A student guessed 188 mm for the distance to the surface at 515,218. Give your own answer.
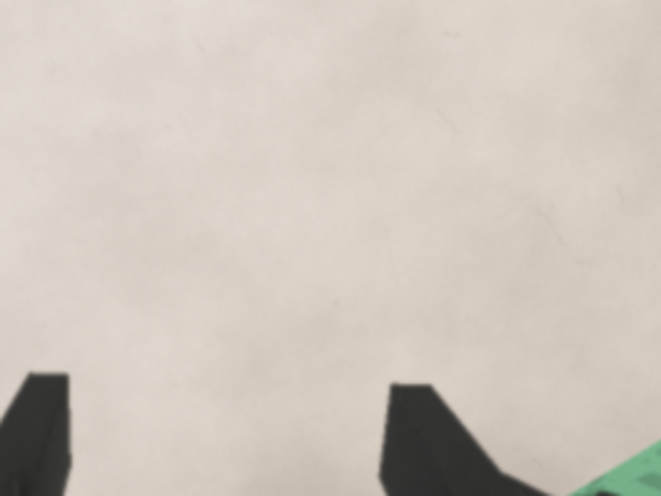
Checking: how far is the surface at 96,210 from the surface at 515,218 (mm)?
~138 mm.
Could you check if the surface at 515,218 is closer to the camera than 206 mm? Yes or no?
No.
